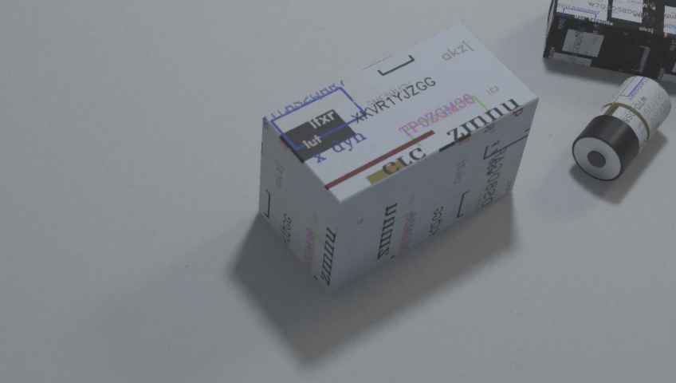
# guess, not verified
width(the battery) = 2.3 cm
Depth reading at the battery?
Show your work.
Real size: about 3.2 cm
Edges: (600, 110), (644, 146)
Apparent size = sqrt((644 - 600)^2 + (146 - 110)^2) = 57 px
Focal length: about 1280 px
Distance from the camera = focal length * real size / apparent size = 1280 * 3.2 / 57 = 71.9 cm
